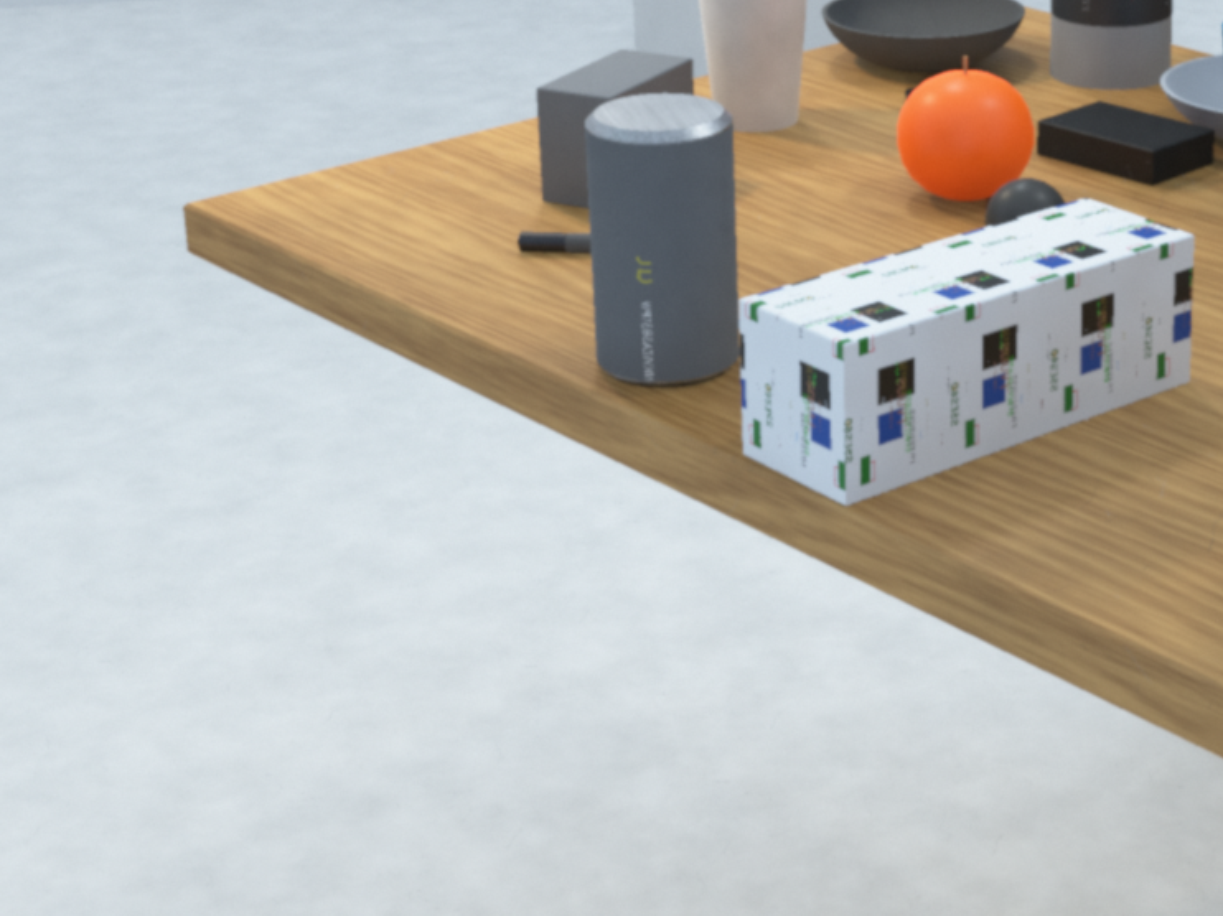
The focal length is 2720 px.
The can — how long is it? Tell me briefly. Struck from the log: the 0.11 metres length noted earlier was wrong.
I'd put the can at 0.13 metres.
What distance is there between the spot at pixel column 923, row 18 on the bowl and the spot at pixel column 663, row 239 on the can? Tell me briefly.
Just about 0.61 metres.
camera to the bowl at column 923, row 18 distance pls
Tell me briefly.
1.79 metres.
